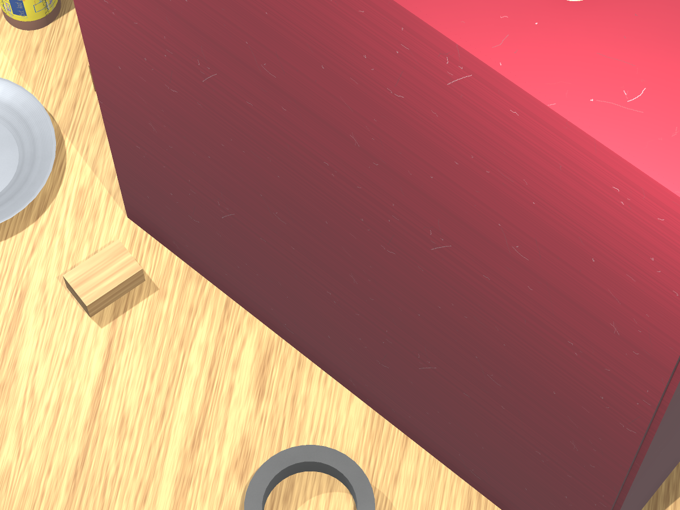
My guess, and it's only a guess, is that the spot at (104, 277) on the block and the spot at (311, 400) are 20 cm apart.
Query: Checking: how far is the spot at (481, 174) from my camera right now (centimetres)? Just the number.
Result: 95.8
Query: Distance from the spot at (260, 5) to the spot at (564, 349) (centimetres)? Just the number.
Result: 28.4
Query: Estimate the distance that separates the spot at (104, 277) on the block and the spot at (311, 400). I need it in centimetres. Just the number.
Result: 20.5
